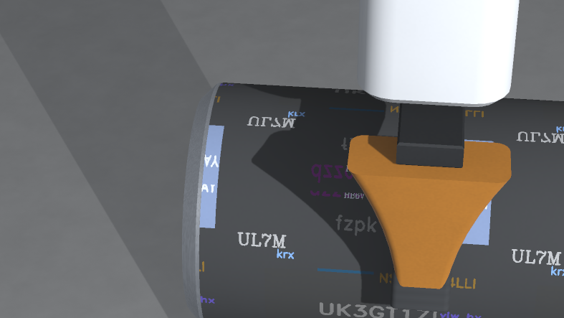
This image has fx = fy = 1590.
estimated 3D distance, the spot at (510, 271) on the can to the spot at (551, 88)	89.8 inches
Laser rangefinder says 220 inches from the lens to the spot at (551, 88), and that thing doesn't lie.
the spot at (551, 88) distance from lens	220 inches
